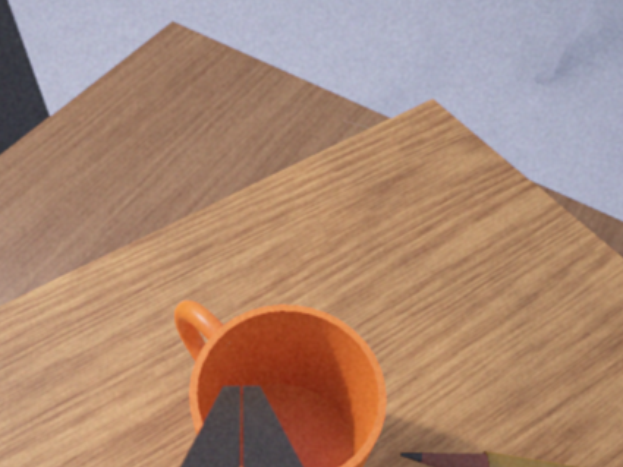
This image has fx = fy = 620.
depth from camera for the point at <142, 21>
About 77.3 inches.
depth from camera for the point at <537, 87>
I'd estimate 74 inches.
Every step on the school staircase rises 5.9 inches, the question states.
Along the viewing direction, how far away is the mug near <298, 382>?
I'd say 12.7 inches.
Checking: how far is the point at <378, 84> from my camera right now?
Looks like 72.7 inches.
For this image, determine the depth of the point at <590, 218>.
Estimated at 16.6 inches.
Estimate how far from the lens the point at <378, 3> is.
I'd estimate 82.3 inches.
